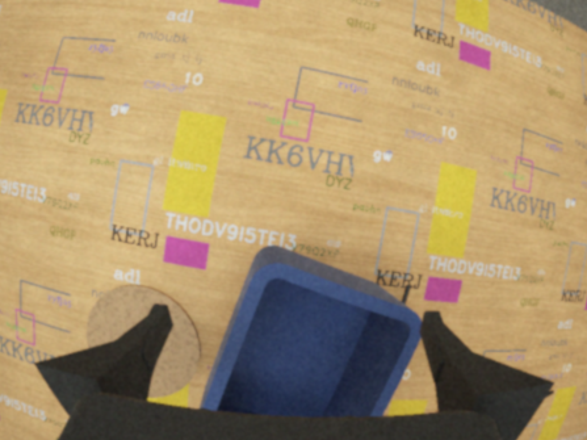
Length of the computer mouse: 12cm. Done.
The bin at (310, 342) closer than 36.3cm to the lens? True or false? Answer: True.
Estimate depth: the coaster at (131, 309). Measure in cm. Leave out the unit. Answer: 24.5
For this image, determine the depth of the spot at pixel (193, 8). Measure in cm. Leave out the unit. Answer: 23.9
